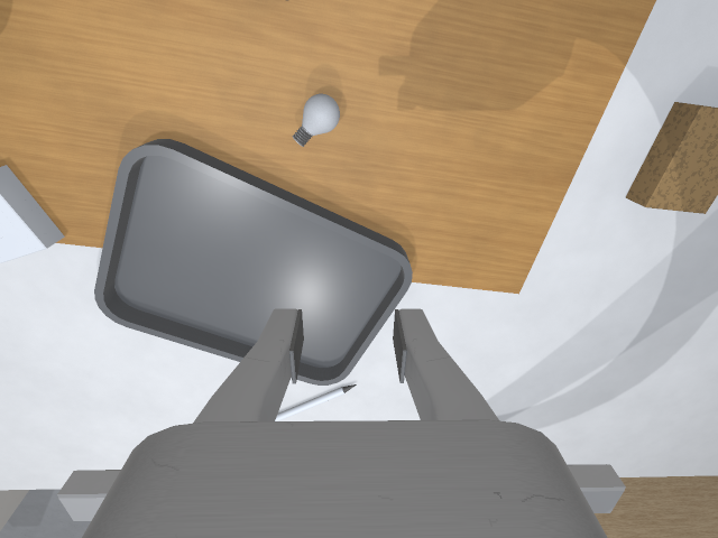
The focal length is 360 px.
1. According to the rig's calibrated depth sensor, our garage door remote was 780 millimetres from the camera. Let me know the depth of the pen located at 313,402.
446 millimetres
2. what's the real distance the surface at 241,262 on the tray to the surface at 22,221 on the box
171 millimetres
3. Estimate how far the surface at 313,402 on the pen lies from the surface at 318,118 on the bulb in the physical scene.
333 millimetres
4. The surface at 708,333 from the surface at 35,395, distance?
806 millimetres
